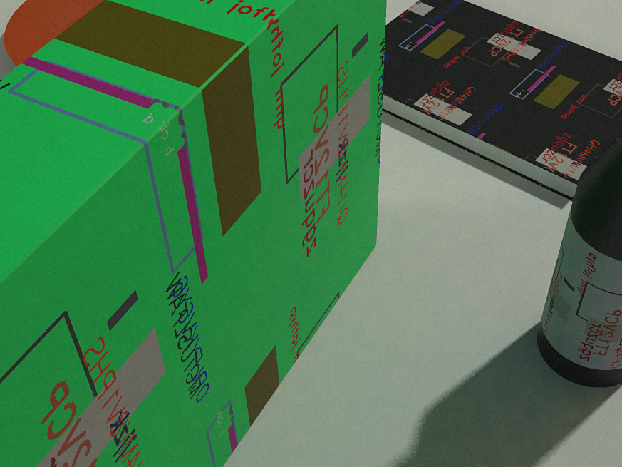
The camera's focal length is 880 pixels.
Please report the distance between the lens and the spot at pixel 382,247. 49.1 cm
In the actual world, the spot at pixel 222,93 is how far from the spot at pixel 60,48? 5.5 cm
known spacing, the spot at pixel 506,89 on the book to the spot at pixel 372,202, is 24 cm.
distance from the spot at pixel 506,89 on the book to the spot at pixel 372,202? 24 cm
